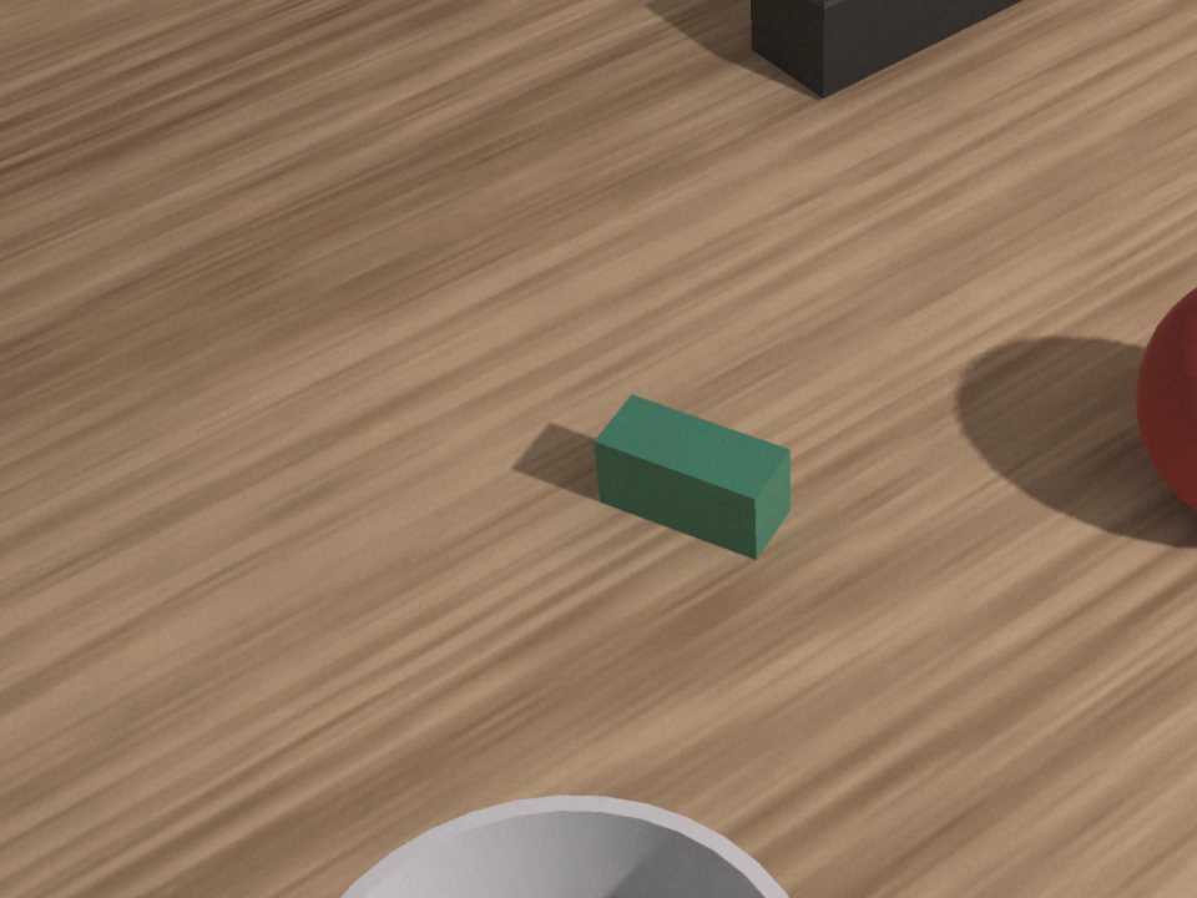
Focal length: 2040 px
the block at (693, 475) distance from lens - 456 mm
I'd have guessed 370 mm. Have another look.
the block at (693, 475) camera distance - 456 mm
